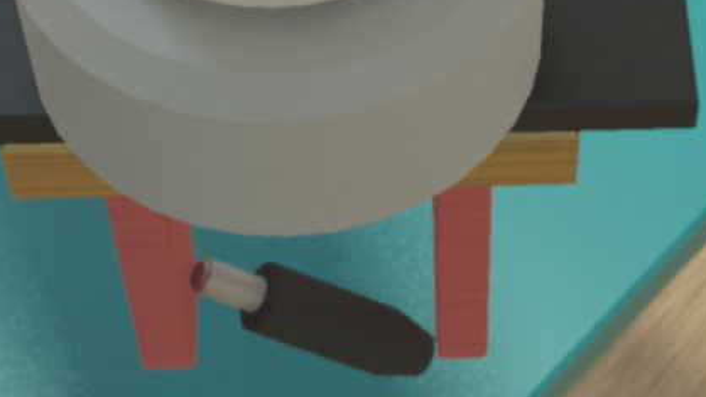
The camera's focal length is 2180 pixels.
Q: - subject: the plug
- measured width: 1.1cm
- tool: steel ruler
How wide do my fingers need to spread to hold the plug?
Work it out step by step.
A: True size ≈ 1.1 cm (as stated)
So the width is 1.1 cm.
